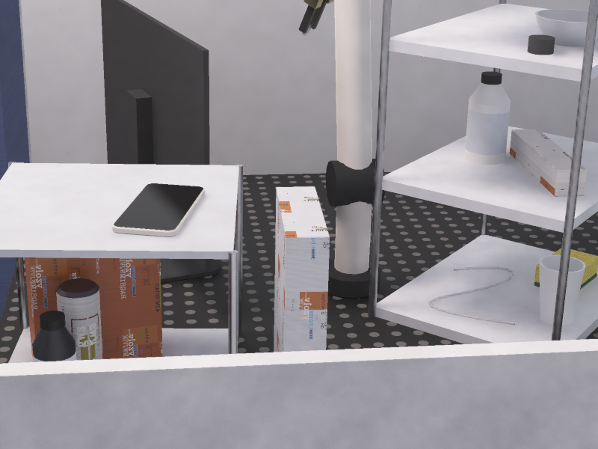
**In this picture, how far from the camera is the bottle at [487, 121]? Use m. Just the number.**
1.65

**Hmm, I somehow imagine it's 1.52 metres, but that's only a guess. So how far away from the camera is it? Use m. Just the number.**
1.65

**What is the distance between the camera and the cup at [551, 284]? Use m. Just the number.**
1.6

